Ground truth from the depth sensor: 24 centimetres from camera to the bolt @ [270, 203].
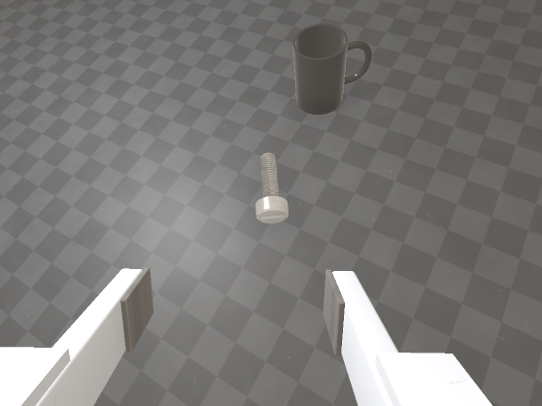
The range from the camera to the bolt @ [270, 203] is 24 centimetres.
